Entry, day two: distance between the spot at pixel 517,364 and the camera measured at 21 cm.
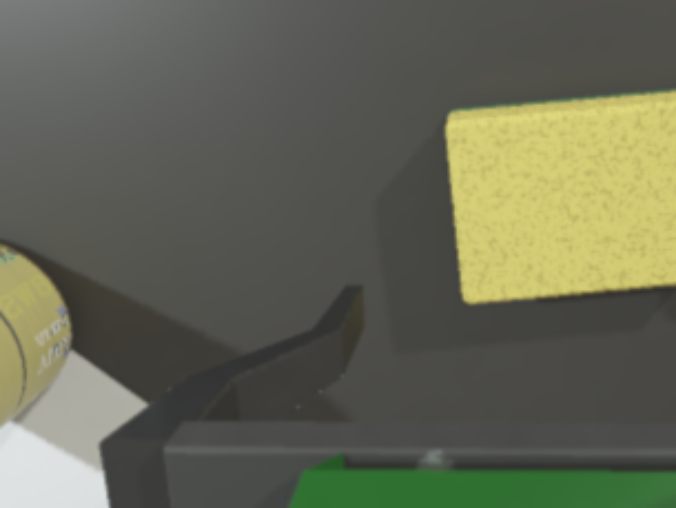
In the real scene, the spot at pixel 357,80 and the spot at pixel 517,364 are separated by 11.6 cm, point to point.
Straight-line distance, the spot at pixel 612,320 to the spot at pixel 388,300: 8 cm.
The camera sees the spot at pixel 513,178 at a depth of 15.9 cm.
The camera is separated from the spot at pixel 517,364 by 21 cm.
